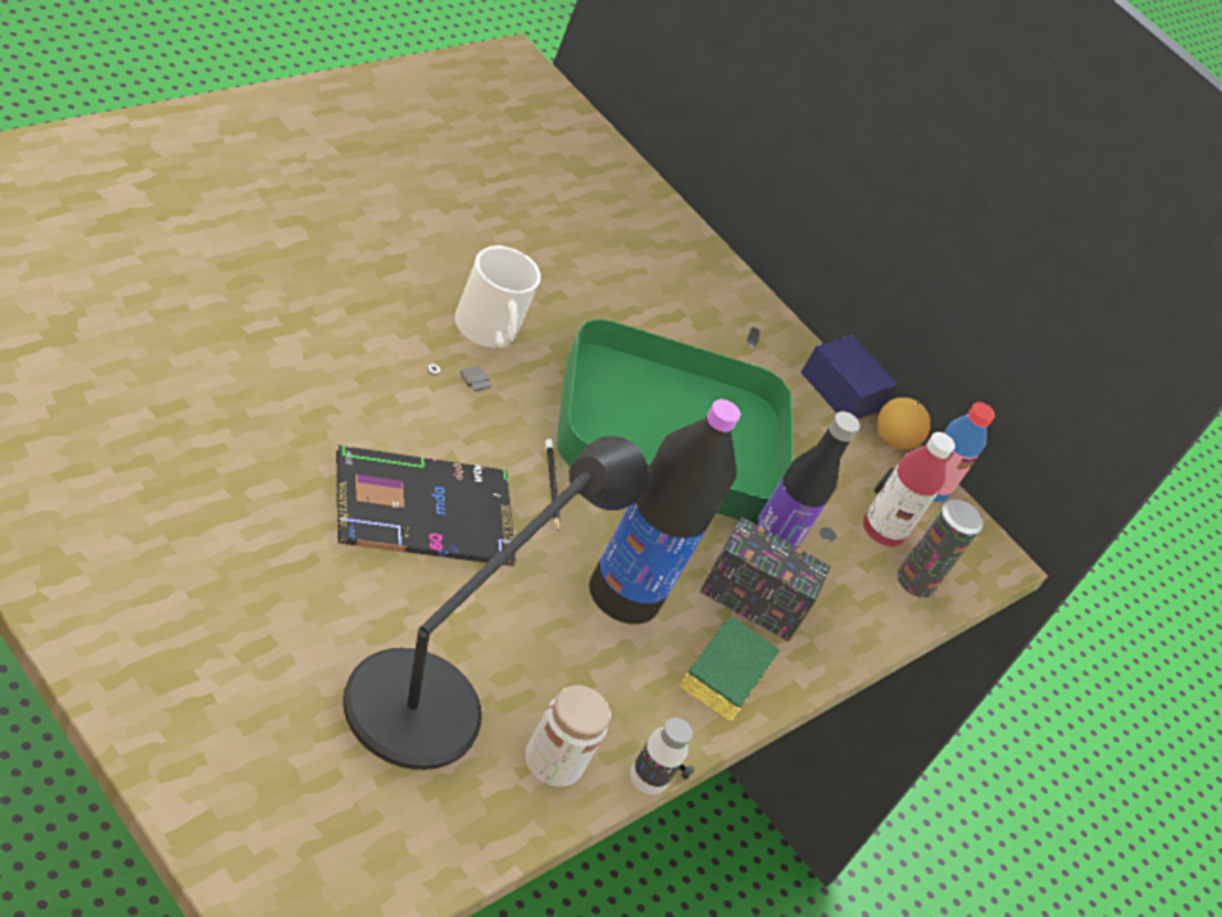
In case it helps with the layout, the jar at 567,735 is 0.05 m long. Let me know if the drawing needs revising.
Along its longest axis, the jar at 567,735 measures 0.05 m.
